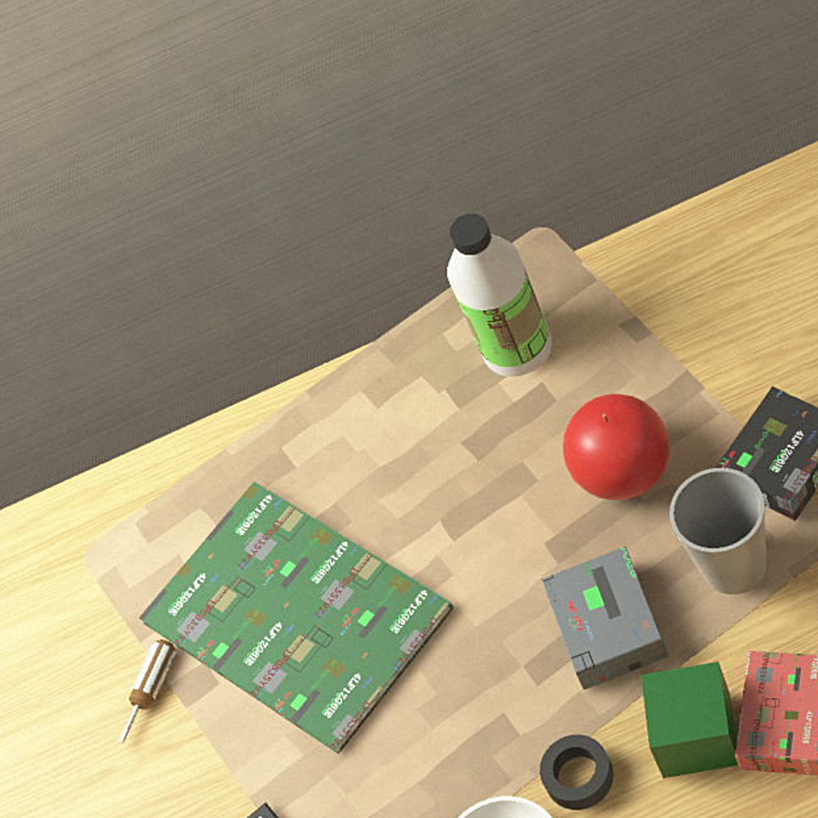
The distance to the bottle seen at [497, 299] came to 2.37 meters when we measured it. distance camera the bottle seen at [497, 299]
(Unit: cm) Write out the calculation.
Depth = 237.0 cm (from the question)
No estimate is needed, so the answer is 237.0 cm.
